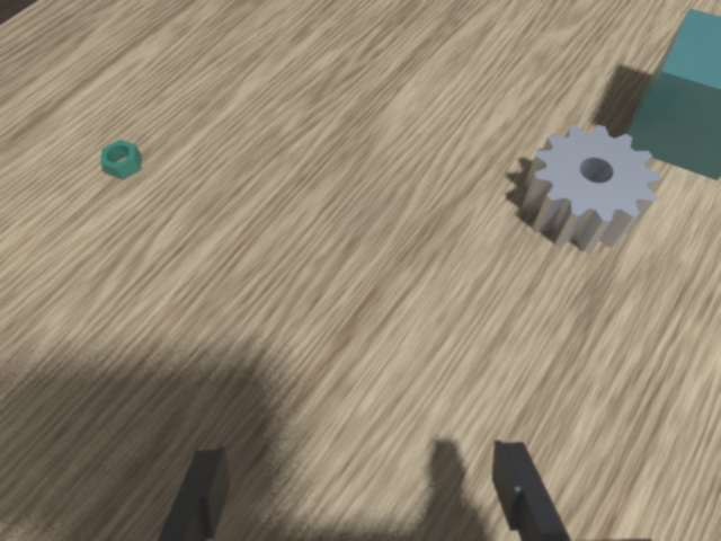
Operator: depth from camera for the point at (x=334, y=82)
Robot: The point at (x=334, y=82) is at a depth of 22.3 centimeters.
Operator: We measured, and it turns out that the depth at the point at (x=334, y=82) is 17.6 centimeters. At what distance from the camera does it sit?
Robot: The camera is separated from the point at (x=334, y=82) by 17.6 centimeters.
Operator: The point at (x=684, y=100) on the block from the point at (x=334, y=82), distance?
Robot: A straight line from the point at (x=684, y=100) on the block to the point at (x=334, y=82) would be 10.3 centimeters long.
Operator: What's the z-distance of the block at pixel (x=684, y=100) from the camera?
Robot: The z-distance from the camera to the block at pixel (x=684, y=100) is 13.6 centimeters.
